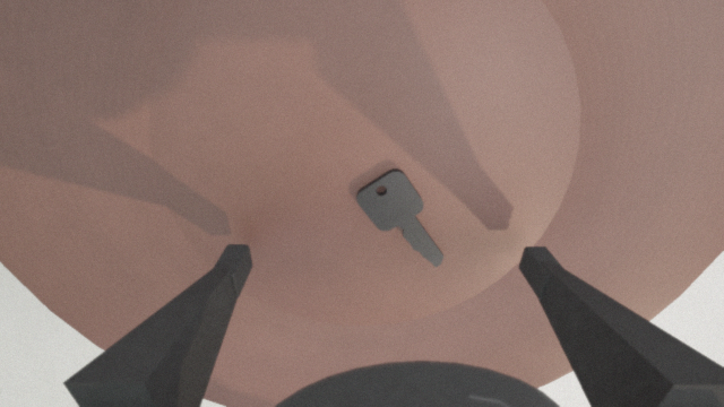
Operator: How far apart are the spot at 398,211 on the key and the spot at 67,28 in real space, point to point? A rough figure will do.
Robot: 11 cm or so.
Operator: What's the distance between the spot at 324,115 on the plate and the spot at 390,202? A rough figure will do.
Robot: Estimated: 4 cm.
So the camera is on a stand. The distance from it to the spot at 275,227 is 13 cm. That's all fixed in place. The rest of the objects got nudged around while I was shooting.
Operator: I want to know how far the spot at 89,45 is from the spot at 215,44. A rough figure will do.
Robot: Straight line: 3 cm.
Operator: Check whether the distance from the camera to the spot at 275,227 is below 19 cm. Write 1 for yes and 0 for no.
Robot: 1
